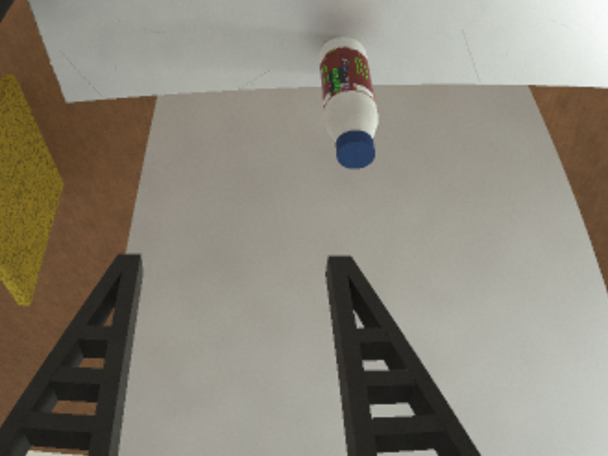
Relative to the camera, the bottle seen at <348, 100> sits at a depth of 47cm.
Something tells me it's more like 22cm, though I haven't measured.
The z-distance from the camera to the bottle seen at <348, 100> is 47cm.
